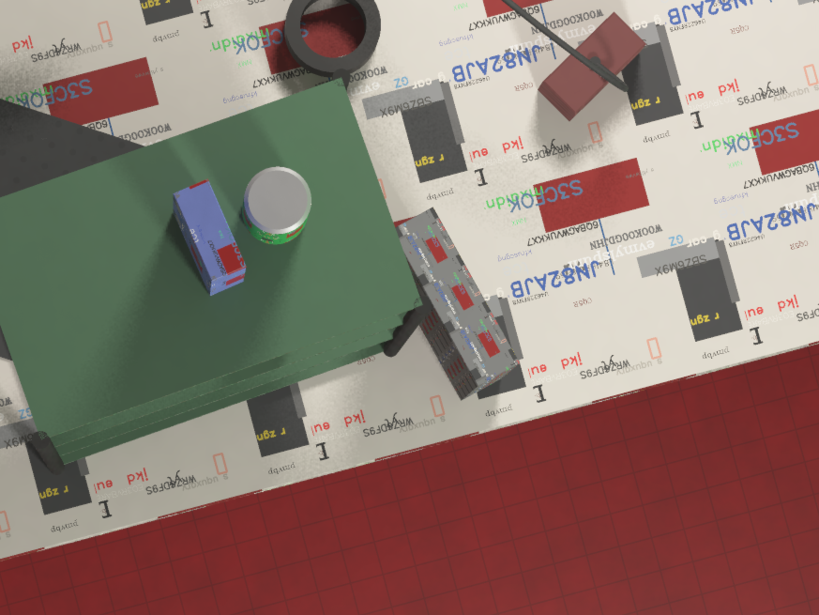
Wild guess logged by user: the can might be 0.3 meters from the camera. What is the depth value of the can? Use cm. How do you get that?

True size ≈ 6.6 cm
Opposite edges: (243, 205), (310, 205)
Size in pixels = 310 − 243 = 67 px
Focal length ≈ 4540 px
Depth = focal length × true size / size in pixels = 4540 × 6.6 / 67 = 447.2 cm
